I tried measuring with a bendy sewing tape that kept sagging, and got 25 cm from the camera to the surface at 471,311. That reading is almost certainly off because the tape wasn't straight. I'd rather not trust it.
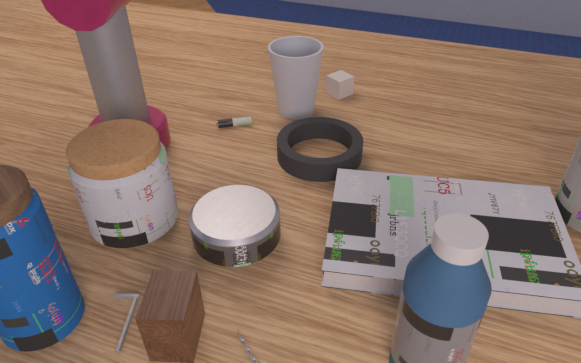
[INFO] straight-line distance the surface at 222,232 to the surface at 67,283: 12.9 cm
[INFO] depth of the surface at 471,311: 28.7 cm
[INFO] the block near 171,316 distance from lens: 34.1 cm
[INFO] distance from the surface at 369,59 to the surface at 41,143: 49.9 cm
